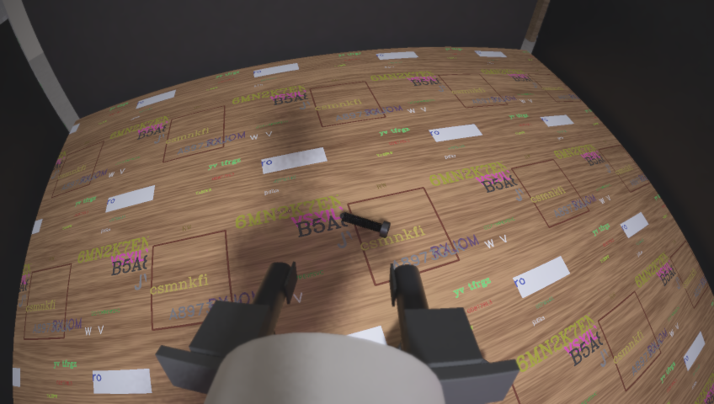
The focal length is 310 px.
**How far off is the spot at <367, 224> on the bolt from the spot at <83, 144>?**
46.6 cm

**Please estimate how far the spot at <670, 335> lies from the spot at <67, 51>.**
97 cm

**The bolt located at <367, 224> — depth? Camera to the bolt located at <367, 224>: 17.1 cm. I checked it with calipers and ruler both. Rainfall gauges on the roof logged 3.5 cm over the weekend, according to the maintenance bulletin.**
17.1 cm

